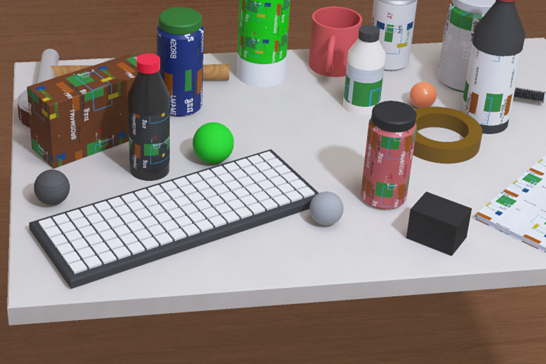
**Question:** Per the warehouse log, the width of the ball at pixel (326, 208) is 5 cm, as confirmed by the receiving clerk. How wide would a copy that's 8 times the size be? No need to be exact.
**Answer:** 40 cm

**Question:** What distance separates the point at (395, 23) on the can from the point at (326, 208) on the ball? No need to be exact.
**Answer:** 53 cm

